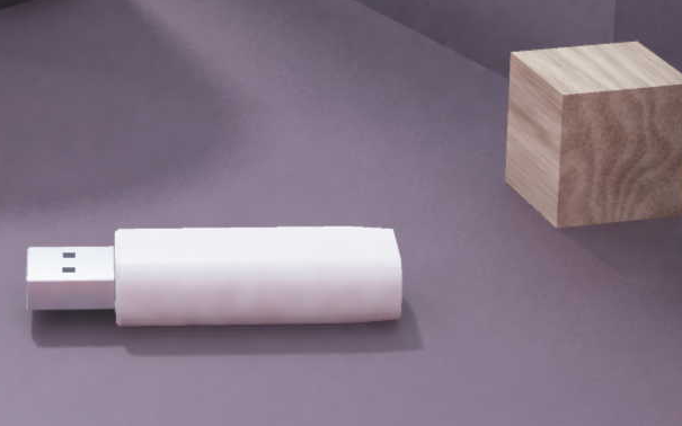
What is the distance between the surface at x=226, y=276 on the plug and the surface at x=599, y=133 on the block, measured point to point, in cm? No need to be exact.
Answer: 7
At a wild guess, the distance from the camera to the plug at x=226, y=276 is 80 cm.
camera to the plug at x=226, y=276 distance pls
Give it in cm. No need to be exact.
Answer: 38
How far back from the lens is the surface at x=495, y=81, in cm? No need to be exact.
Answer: 49
